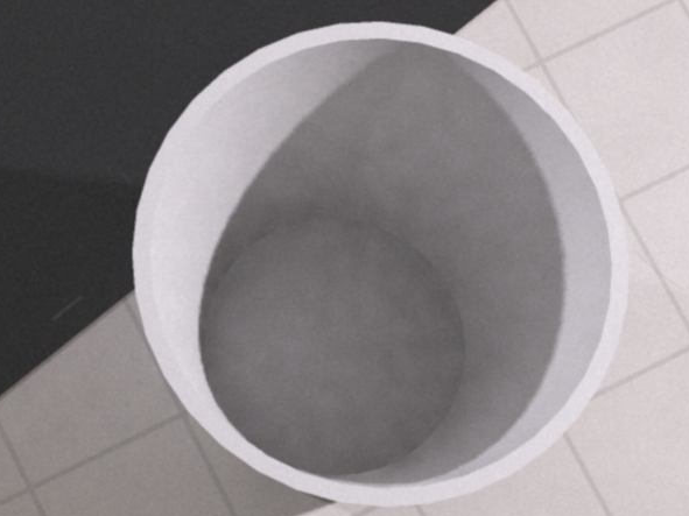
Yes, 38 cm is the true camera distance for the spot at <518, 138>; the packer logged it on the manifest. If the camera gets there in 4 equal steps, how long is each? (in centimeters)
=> 9.5 centimeters
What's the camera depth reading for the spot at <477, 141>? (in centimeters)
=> ~39 centimeters
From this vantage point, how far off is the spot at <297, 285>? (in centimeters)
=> ~43.1 centimeters
